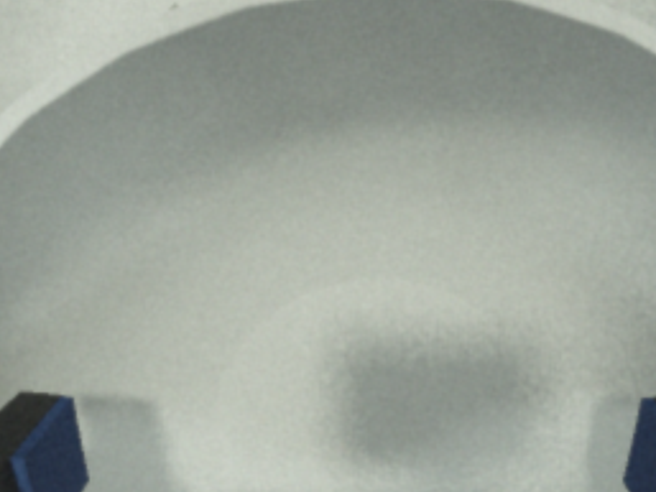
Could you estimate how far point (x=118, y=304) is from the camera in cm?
13.1 cm
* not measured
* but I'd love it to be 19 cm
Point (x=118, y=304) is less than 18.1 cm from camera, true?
yes
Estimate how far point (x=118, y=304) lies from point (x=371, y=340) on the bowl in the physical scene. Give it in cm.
5.7 cm
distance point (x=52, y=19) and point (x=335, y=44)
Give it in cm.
8.1 cm
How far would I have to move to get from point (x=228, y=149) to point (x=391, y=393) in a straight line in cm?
7.1 cm
